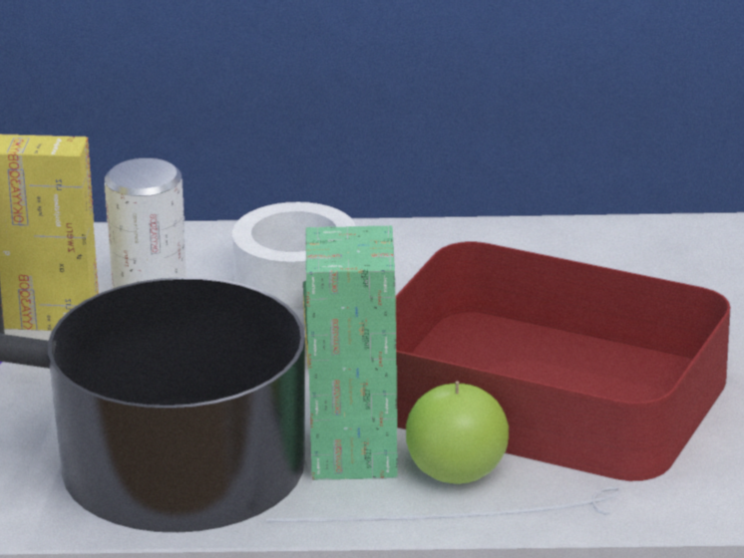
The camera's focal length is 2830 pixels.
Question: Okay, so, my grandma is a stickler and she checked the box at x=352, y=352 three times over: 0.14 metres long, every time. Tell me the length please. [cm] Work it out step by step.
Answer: Real size ≈ 14.0 cm (your figure)
Answer: 14.0 cm
